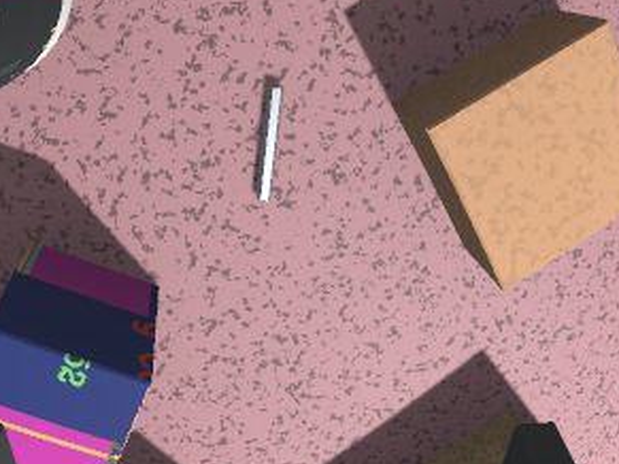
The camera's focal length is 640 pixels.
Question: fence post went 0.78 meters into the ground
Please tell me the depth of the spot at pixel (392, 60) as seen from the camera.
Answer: around 0.2 meters

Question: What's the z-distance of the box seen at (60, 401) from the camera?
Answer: around 0.162 meters

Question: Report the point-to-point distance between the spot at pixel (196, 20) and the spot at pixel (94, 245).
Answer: around 0.082 meters

